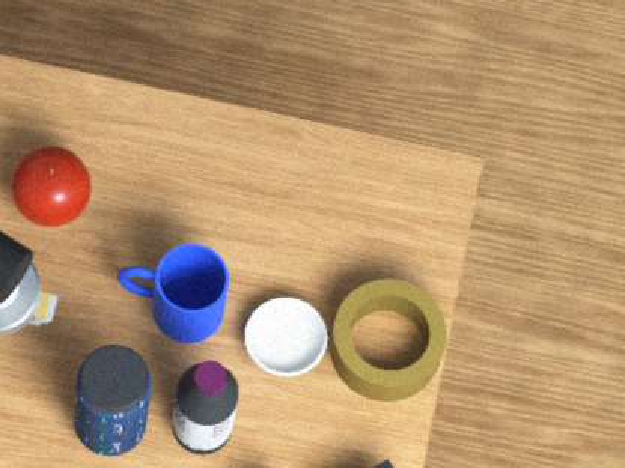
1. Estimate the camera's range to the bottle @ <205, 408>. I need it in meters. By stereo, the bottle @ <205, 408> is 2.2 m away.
2.2
